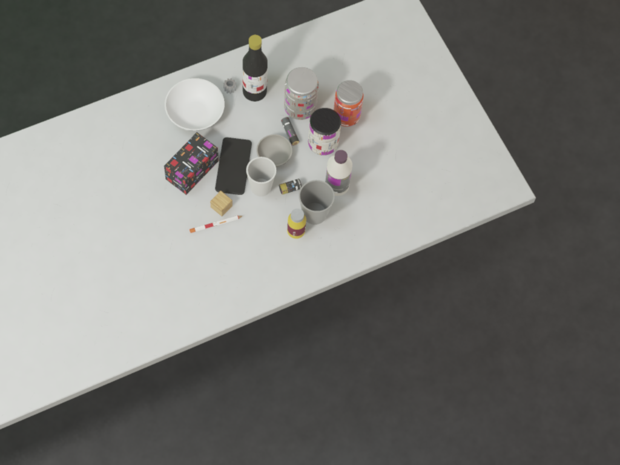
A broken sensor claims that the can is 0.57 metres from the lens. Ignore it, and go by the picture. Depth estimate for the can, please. about 3.15 metres
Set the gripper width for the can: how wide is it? about 0.07 metres
